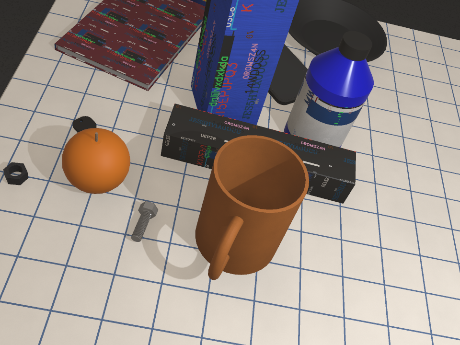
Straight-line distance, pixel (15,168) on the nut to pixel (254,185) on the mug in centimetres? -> Approximately 23.2 cm.
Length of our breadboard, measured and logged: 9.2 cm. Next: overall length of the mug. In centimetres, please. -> Approximately 13.1 cm.
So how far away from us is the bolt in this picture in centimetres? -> Approximately 49.9 cm.
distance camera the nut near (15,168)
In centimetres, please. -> Approximately 51.5 cm.
